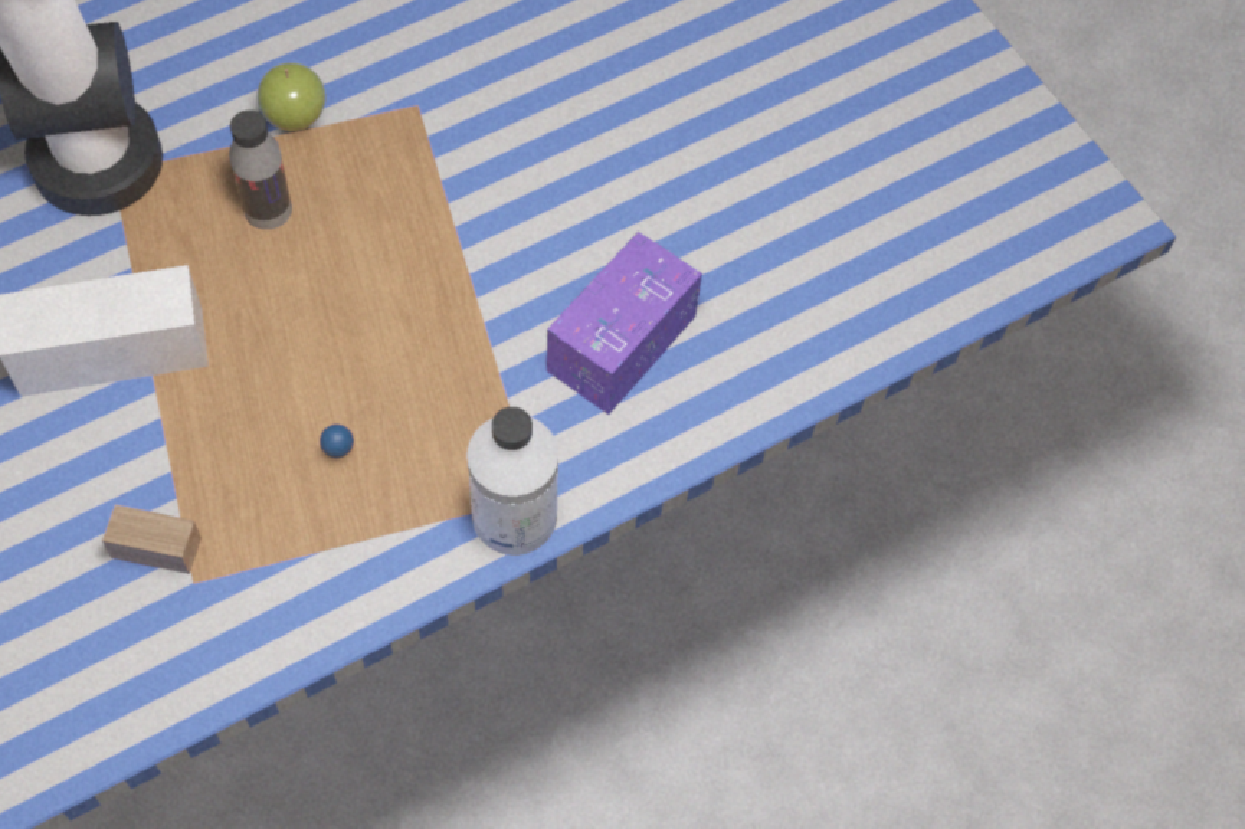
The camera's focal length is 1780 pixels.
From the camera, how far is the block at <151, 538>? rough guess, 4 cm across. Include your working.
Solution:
True span ≈ 4.2 cm
Edges: (146, 565), (157, 513)
Apparent span = √((157 − 146)² + (565 − 513)²) = 53 px
Distance = focal length × true span / apparent span = 1780 × 4.2 / 53 = 141.1 cm
